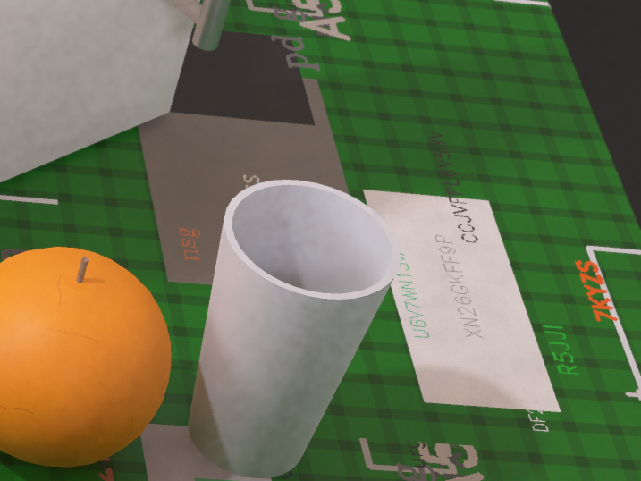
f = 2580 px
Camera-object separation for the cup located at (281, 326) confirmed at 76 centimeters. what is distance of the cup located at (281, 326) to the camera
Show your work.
Depth ≈ 76.0 cm (as stated)
No estimate is needed, so the answer is 76.0 cm.
